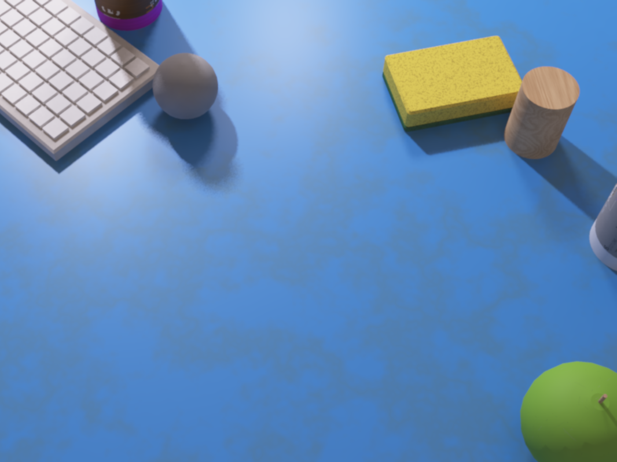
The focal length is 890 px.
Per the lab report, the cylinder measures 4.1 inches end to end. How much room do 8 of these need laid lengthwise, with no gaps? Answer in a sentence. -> That would be 32.8 inches.
